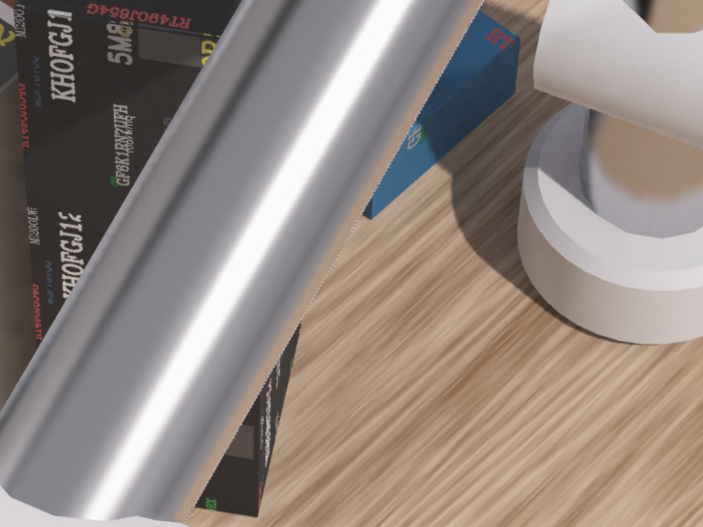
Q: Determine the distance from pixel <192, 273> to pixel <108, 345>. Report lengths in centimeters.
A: 2.3
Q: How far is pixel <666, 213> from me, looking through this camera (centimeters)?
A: 105.1
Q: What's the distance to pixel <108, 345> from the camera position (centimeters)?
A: 74.3
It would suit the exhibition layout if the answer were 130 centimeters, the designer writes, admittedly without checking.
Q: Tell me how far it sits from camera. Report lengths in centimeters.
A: 74.3
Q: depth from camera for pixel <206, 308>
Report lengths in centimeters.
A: 74.5
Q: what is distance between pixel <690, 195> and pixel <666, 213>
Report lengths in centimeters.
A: 0.9
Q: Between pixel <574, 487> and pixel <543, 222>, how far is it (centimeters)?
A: 7.9
